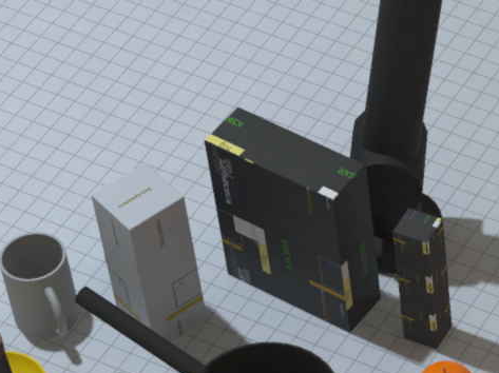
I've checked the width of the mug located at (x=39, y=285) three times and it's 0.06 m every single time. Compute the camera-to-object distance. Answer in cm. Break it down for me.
True size ≈ 6.0 cm (your figure)
Opposite edges: (8, 293), (71, 277)
Size in the image = √((71 − 8)² + (293 − 277)²) = 65 px
Focal length ≈ 2760 px
Distance = focal length × true size ÷ size in the image = 2760 × 6.0 ÷ 65 = 254.8 cm
